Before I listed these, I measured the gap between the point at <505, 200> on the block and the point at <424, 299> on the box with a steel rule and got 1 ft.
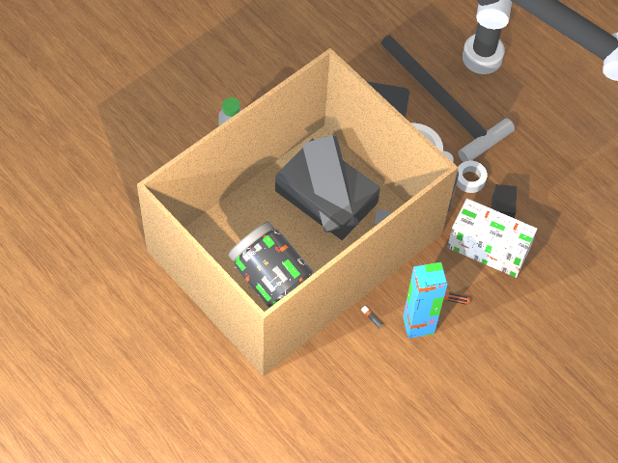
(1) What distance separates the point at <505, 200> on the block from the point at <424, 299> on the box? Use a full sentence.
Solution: As the crow flies, the point at <505, 200> on the block to the point at <424, 299> on the box is 1 ft.
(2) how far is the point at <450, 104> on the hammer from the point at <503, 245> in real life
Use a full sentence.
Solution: The 3D distance between the point at <450, 104> on the hammer and the point at <503, 245> comes to 1 ft.
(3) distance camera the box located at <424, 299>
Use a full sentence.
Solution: The range from the camera to the box located at <424, 299> is 7 ft.
